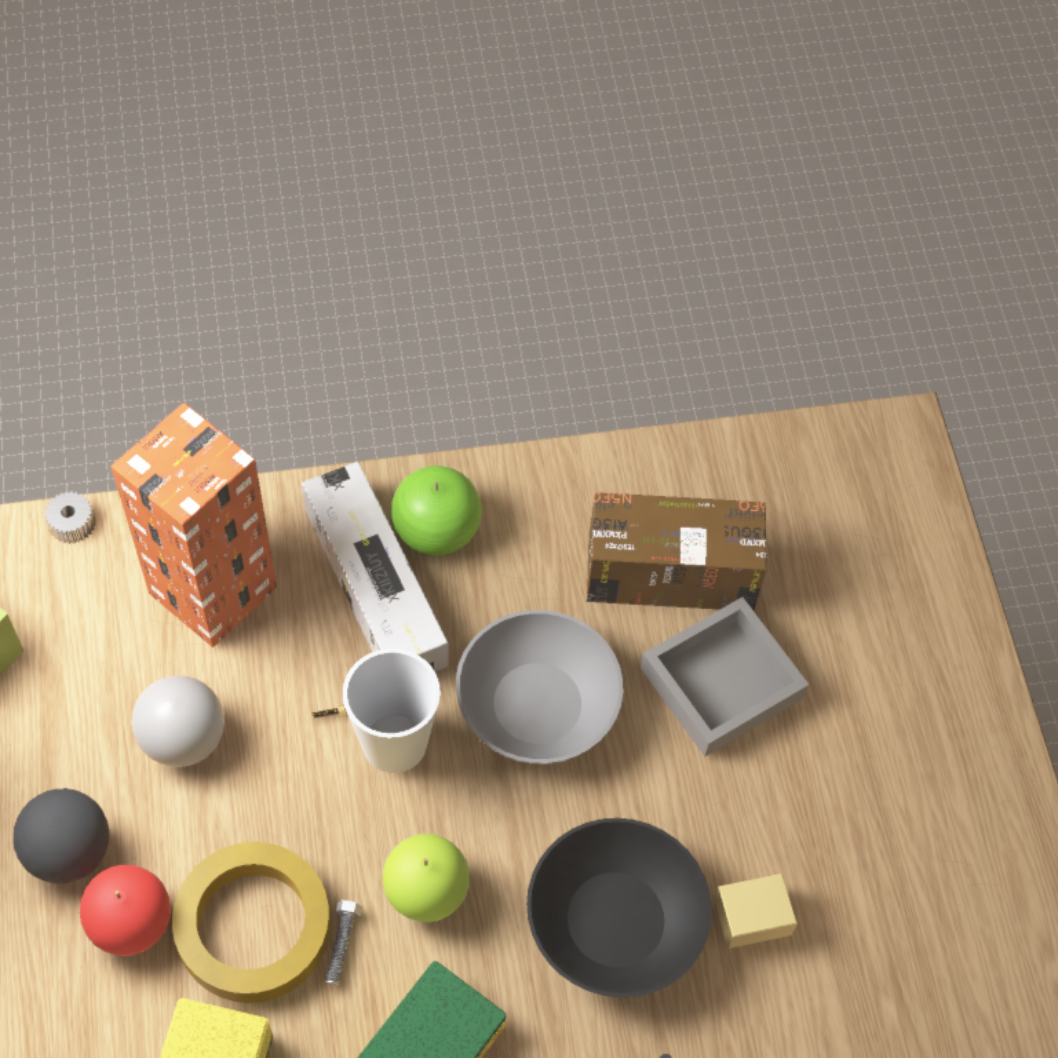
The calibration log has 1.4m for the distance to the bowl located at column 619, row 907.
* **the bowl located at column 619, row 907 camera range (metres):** 1.4
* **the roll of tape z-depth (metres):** 1.39
